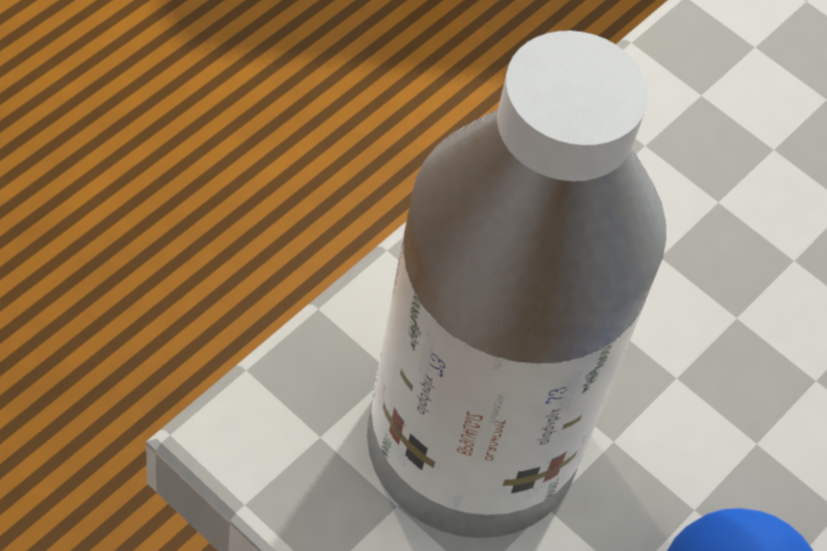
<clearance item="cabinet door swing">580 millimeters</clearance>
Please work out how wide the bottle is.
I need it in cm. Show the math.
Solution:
Distance ~ 43.6 cm
Endpoints: (403, 237), (634, 328)
Span in pixels = sqrt((634 - 403)**2 + (328 - 237)**2) = 248 px
Focal length ~ 1900 px
True span = distance * span in pixels / focal length = 43.6 * 248 / 1900 = 5.7 cm
